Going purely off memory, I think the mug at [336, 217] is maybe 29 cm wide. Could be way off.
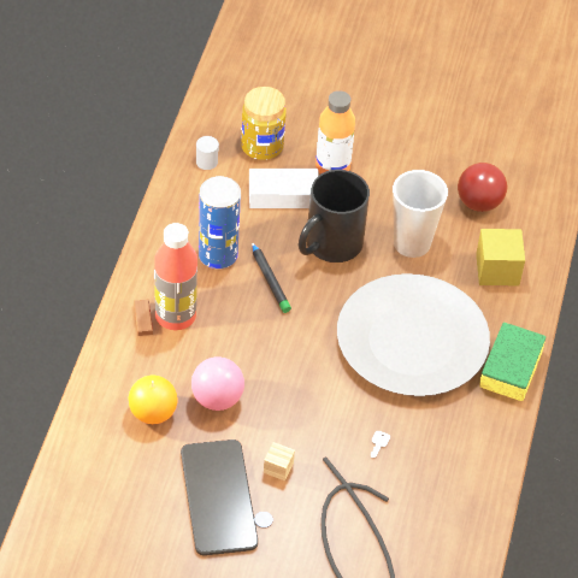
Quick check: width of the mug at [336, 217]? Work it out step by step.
Distance ≈ 248.5 cm
Edge pixels: (309, 209), (365, 222)
Size in the image = √((365 − 309)² + (222 − 209)²) = 57 px
Focal length ≈ 1900 px
Actual size = distance × size in the image ÷ focal length = 248.5 × 57 ÷ 1900 = 7.5 cm
